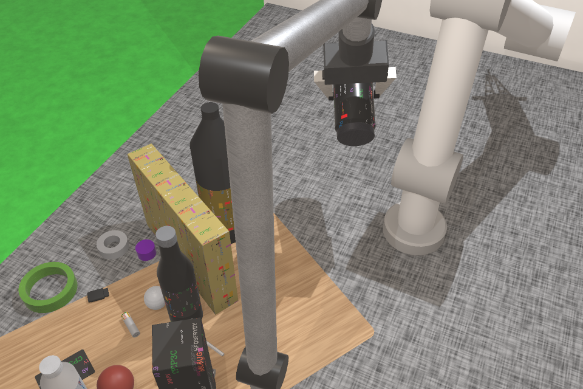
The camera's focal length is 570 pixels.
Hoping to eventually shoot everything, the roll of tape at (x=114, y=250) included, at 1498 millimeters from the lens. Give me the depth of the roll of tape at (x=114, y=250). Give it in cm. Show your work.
Physical span ≈ 5.8 cm
Edge pixels: (98, 249), (127, 240)
Apparent span = sqrt((127 - 98)^2 + (249 - 240)^2) = 30 px
Depth = focal length * physical span / apparent span = 570 * 5.8 / 30 = 110.2 cm
